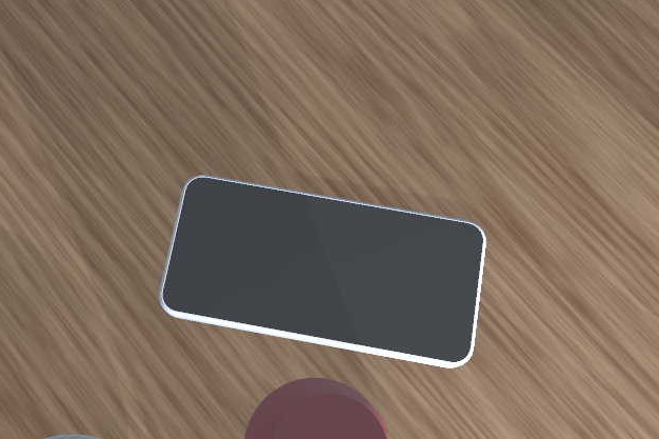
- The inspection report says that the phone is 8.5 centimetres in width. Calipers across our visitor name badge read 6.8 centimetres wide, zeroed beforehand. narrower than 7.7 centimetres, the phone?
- no
